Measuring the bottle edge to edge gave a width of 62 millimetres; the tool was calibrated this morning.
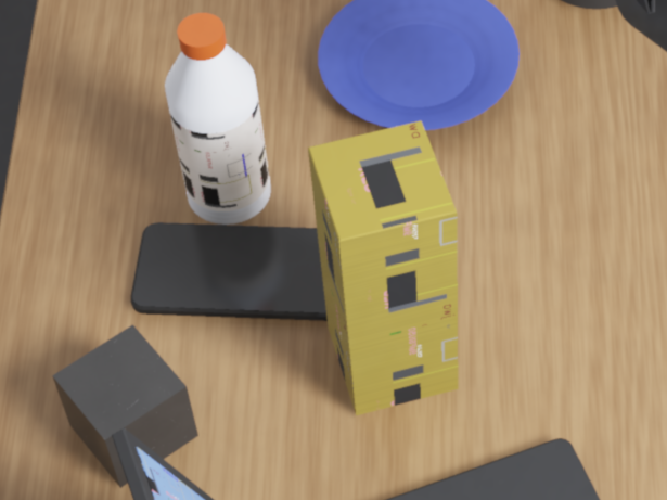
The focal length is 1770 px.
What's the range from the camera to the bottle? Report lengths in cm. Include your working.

Physical size ≈ 6.2 cm (given)
Opposite edges: (172, 127), (259, 109)
Size in pixels = √((259 - 172)² + (127 - 109)²) = 89 px
Distance = focal length × physical size / size in pixels = 1770 × 6.2 / 89 = 123.3 cm
